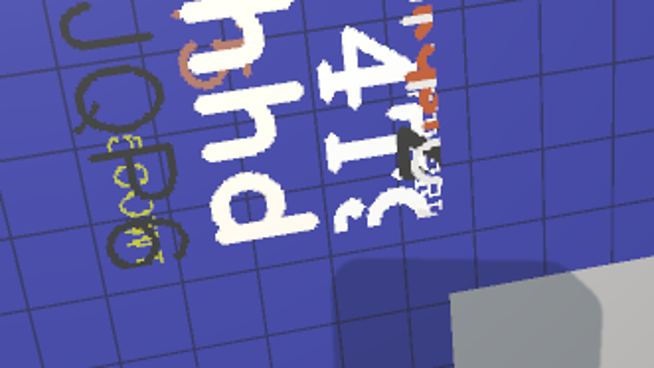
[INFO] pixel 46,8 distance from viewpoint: 15.2 centimeters.
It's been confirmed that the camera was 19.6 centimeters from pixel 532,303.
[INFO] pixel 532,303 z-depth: 19.6 centimeters.
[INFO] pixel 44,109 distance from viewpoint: 15.8 centimeters.
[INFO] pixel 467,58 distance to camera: 17.4 centimeters.
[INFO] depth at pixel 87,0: 15.3 centimeters.
